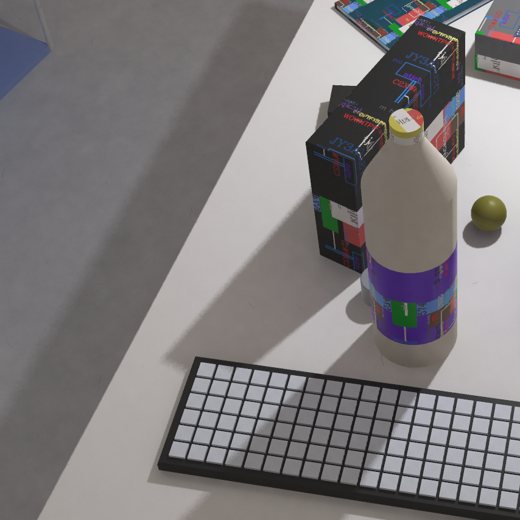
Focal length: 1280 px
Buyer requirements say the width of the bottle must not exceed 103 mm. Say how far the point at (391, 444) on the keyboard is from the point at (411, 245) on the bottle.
approx. 207 mm

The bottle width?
approx. 85 mm

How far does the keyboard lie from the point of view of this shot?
approx. 1242 mm

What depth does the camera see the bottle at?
approx. 1167 mm

